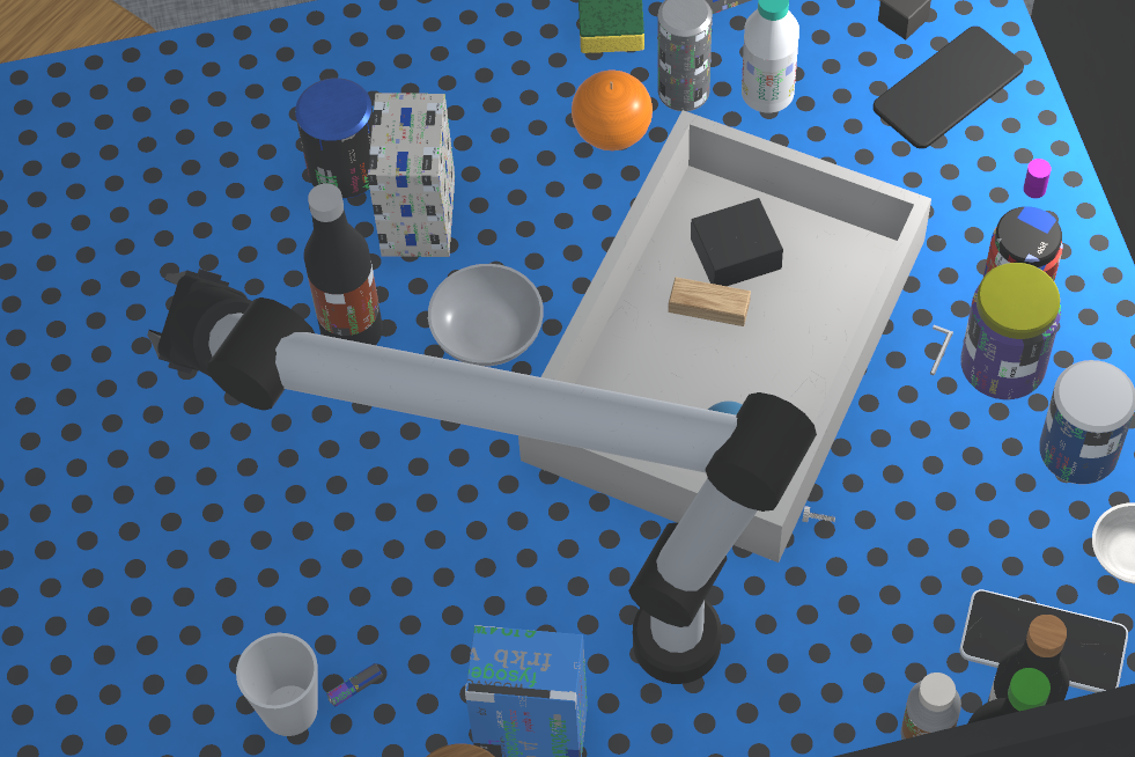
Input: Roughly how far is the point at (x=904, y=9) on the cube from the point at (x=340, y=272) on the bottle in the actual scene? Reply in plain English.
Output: Estimated: 0.67m.
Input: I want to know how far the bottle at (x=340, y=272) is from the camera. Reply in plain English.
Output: Looks like 2.28m.
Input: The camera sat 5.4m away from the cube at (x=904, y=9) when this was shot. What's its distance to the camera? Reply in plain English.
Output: According to the information above, 5.4m.
